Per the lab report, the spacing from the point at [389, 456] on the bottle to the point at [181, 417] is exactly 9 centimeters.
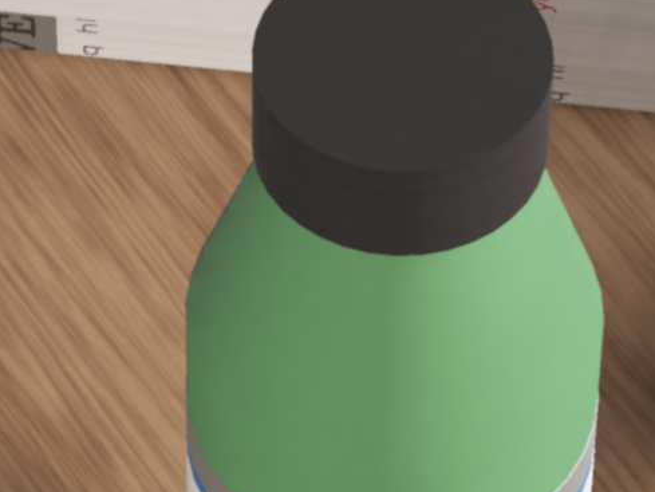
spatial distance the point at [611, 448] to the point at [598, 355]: 8 centimeters
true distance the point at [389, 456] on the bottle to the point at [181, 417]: 9 centimeters
